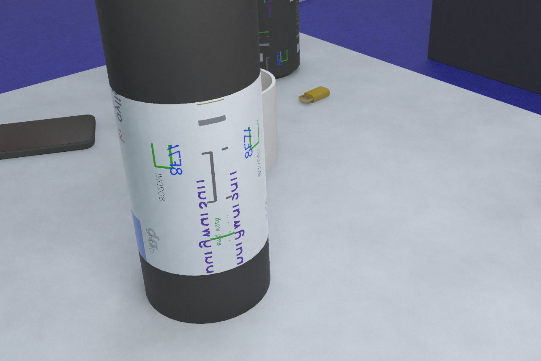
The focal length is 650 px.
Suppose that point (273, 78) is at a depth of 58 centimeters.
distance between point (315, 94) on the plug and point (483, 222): 27 centimeters
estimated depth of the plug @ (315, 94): 71.7 centimeters
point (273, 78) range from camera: 58 centimeters
